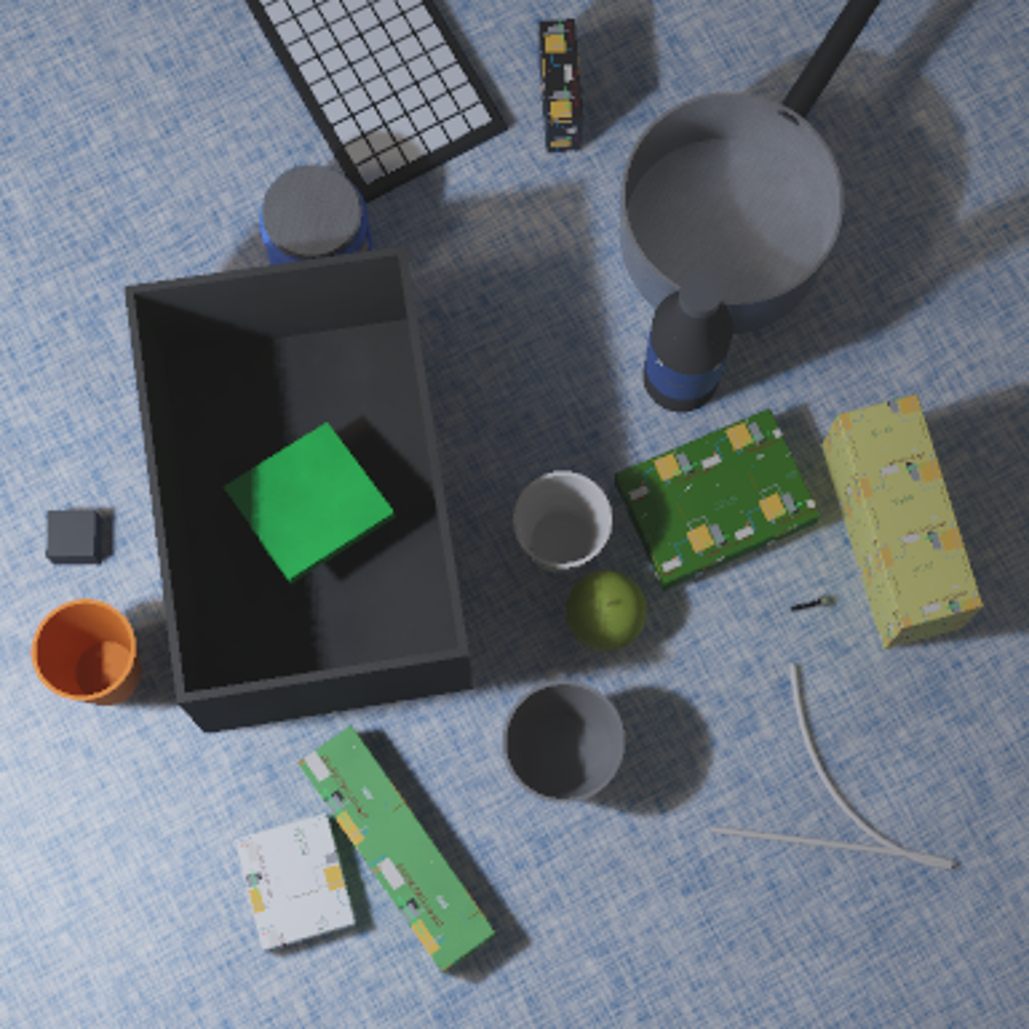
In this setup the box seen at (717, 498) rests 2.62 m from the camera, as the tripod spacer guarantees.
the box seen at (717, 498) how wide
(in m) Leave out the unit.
0.12
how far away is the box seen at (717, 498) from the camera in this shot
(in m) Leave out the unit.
2.62
